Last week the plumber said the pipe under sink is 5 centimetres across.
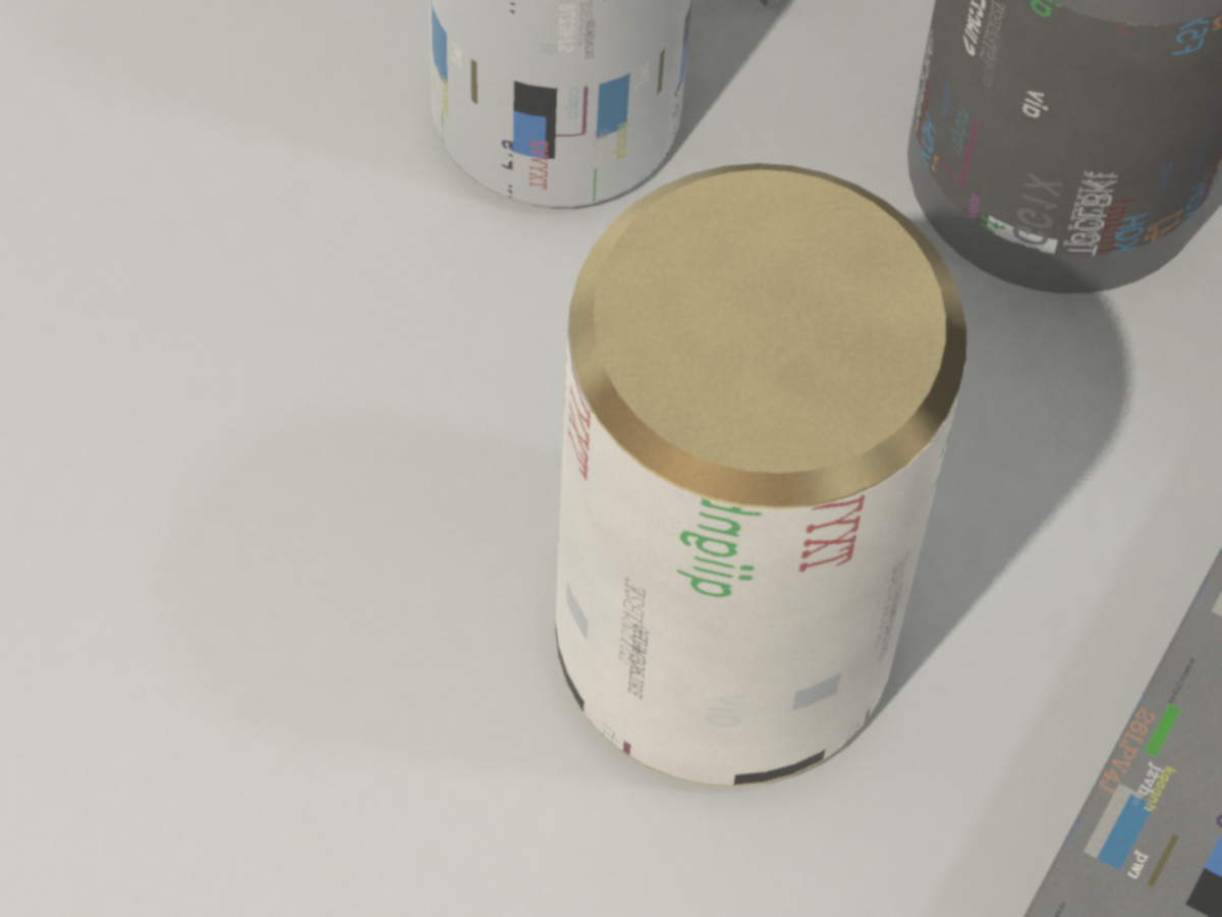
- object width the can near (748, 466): 6 centimetres
